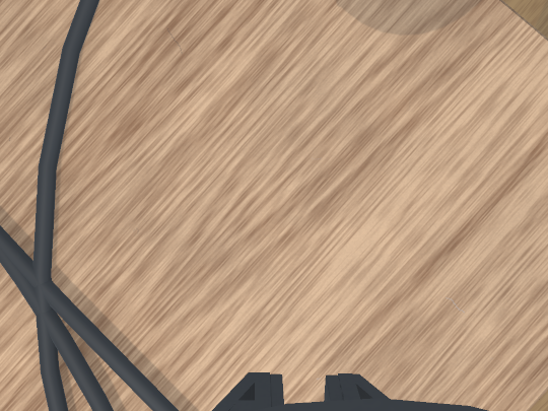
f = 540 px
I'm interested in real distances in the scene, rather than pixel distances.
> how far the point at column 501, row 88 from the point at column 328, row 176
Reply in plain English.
Roughly 3 in in a straight line.
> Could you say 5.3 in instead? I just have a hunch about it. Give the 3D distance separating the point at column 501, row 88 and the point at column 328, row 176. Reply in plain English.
roughly 3 in
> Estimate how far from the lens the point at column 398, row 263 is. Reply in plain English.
About 8.3 in.
